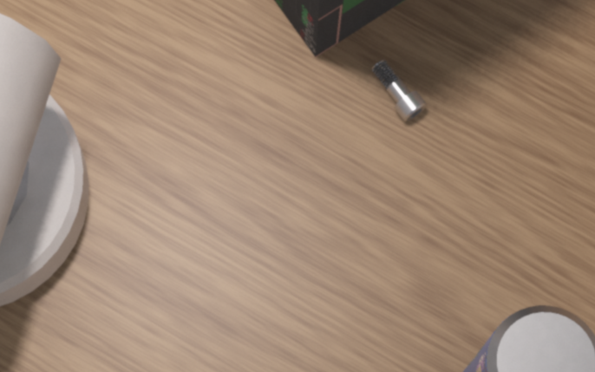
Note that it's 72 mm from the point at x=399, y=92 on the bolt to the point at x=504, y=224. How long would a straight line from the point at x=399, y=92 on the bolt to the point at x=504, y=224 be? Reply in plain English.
Based on your figure, 72 mm.

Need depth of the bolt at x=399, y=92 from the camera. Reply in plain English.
That's 675 mm.

